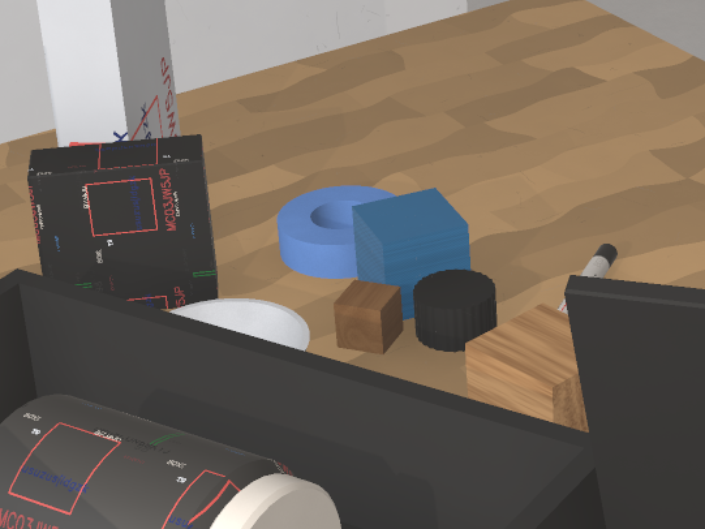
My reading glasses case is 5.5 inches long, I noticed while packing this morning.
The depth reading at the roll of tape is 43.9 inches.
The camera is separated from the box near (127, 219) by 41.8 inches.
